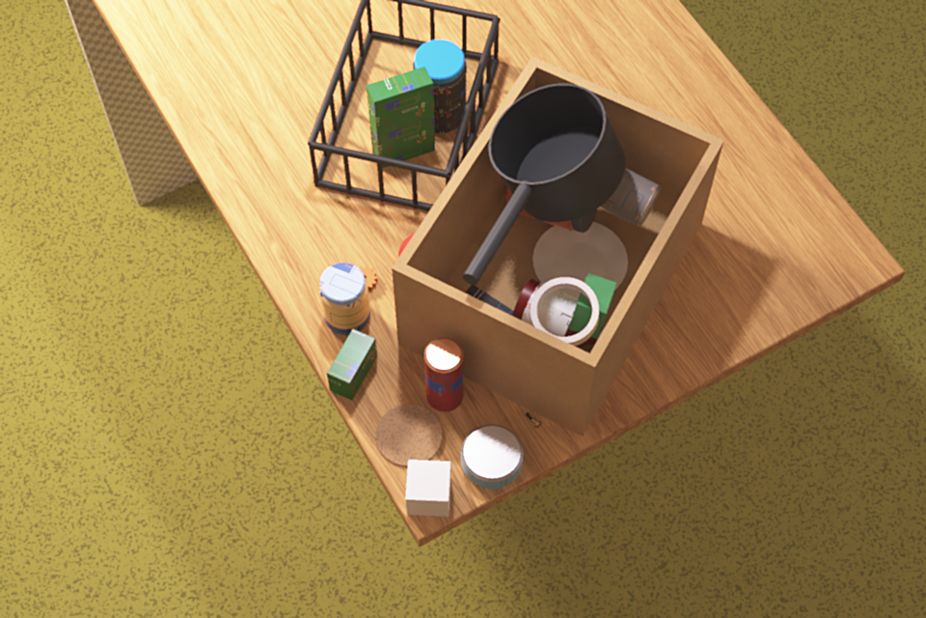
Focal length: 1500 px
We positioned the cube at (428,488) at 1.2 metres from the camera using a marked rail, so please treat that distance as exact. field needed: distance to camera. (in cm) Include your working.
Distance ≈ 120.0 cm (from the question)
No estimate is needed, so the answer is 120.0 cm.
